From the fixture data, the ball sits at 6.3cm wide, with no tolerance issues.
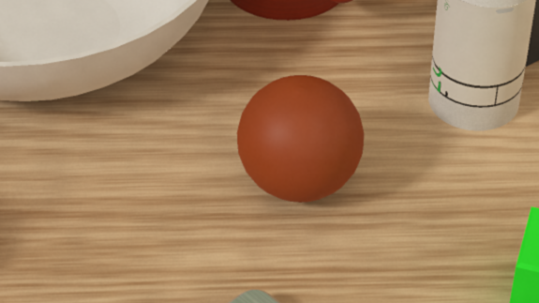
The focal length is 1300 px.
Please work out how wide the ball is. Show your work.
Physical size = 6.3 cm (from the question)
Answer: 6.3 cm
